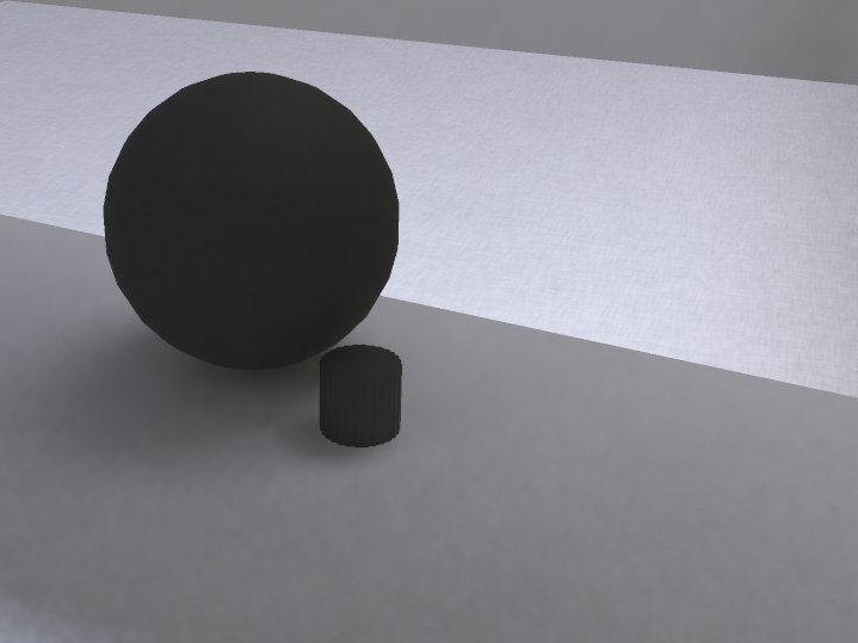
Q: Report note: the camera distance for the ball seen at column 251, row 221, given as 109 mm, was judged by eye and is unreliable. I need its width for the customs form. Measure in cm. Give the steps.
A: Depth ≈ 31.7 cm
Edges: (104, 220), (397, 220)
Span in pixels = 397 - 104 = 293 px
Focal length ≈ 1460 px
Actual span = depth * span in pixels / focal length = 31.7 * 293 / 1460 = 6.4 cm
